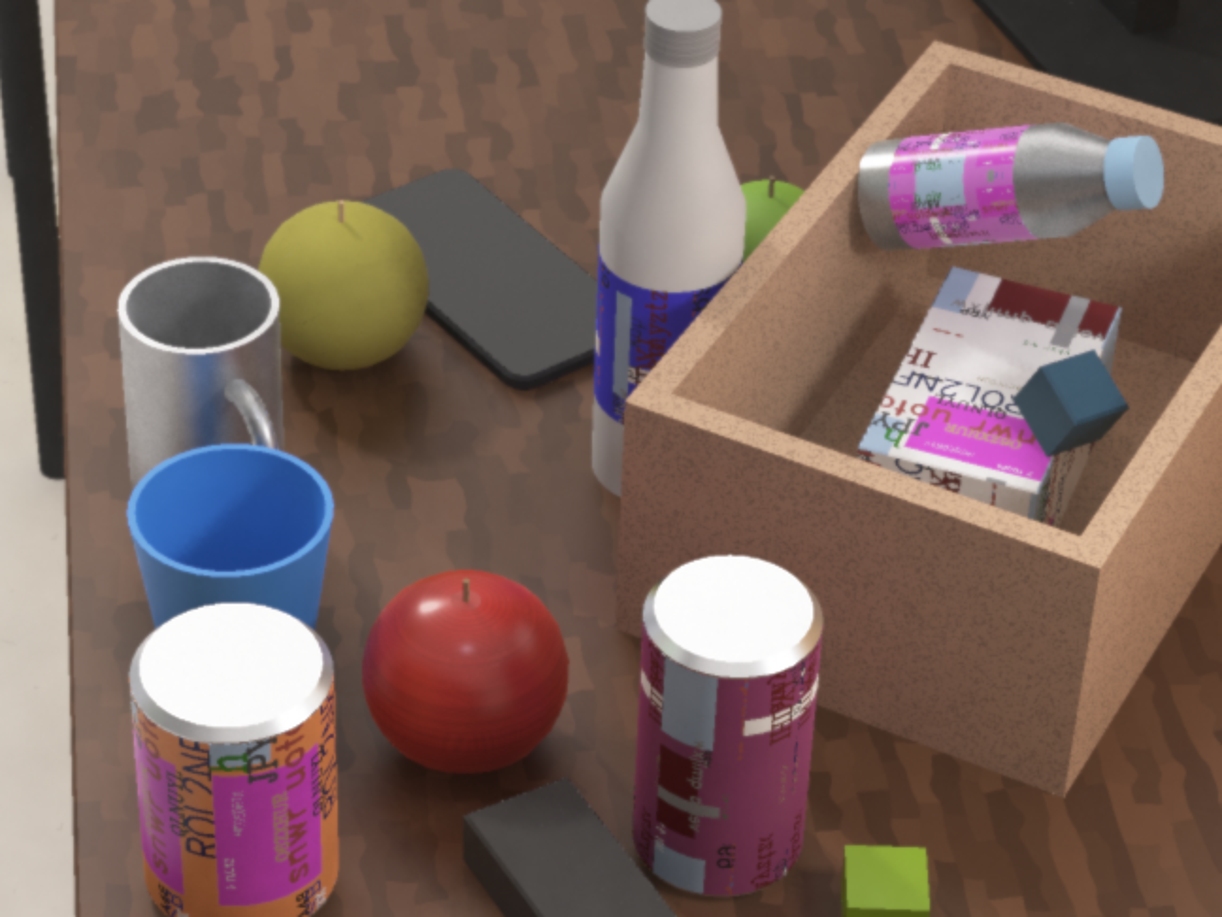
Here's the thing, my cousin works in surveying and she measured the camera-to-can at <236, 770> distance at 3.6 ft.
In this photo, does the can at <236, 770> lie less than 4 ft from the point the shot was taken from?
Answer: Yep
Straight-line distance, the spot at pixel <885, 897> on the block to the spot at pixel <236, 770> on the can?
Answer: Roughly 0.7 ft
